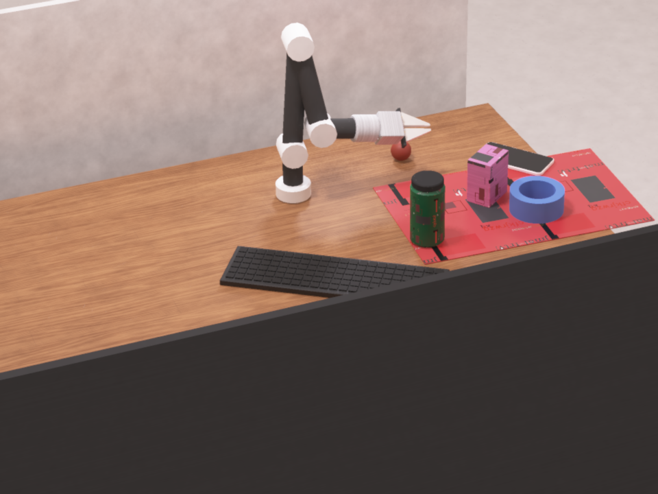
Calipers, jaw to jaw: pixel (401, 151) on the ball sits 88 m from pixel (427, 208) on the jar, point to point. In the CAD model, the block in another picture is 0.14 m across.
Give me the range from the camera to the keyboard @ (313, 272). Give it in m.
Approx. 3.8 m.
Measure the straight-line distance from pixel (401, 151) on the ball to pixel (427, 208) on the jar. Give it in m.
It looks closer to 0.36 m, so I'd double-check that 88 m.
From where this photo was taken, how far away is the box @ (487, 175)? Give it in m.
Approx. 3.98 m.
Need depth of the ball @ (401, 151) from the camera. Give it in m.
Approx. 4.17 m.
